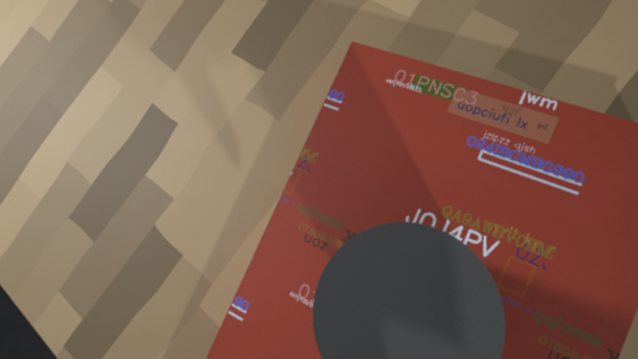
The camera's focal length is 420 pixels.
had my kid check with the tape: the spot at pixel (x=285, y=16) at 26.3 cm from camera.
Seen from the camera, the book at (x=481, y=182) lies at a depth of 17.6 cm.
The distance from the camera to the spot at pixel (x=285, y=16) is 26.3 cm.
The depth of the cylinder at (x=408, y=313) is 9.4 cm.
